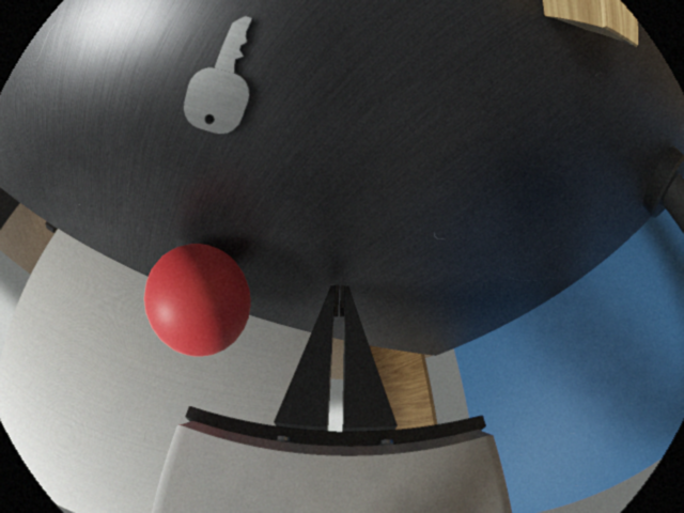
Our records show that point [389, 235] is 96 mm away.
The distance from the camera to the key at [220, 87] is 44 mm.
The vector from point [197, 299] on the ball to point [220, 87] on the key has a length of 63 mm.
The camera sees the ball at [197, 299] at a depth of 64 mm.
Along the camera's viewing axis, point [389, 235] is 96 mm out.
